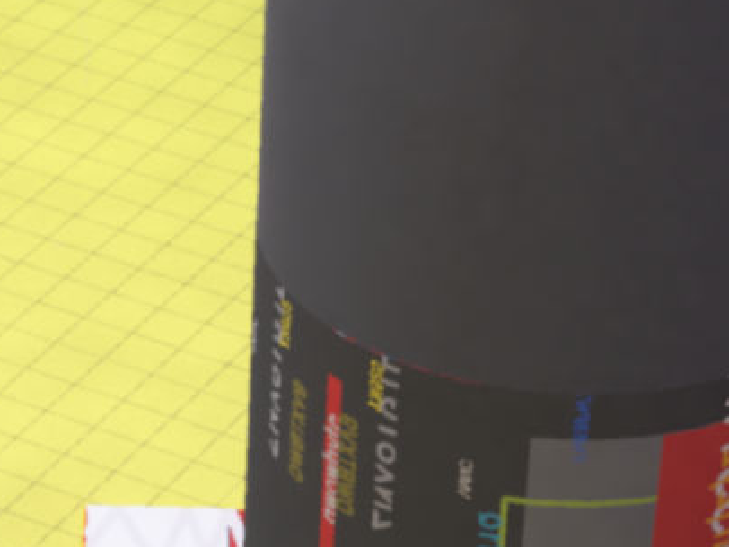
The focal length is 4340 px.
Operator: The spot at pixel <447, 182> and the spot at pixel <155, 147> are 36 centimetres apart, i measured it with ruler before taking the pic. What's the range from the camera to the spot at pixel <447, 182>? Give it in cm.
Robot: 50.6 centimetres
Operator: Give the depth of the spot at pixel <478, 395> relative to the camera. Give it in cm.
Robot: 51.9 centimetres
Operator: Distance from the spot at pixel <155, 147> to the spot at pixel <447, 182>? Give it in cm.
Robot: 36 centimetres
